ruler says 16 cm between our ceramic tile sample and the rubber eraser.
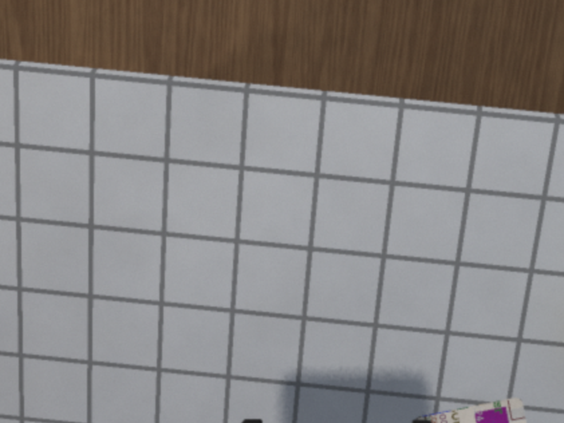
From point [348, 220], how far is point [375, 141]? 3.9 cm
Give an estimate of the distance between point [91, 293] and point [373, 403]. 14.9 cm
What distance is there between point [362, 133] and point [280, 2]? 93.4 cm
